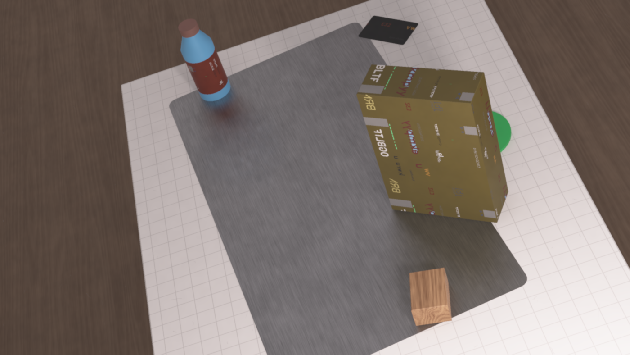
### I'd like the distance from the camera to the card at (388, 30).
Around 6.1 ft.

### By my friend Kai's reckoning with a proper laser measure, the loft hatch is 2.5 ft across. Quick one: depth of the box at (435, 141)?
Around 4.8 ft.

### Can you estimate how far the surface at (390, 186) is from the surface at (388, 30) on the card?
Around 1.3 ft.

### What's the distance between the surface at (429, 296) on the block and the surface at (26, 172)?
Around 5.5 ft.

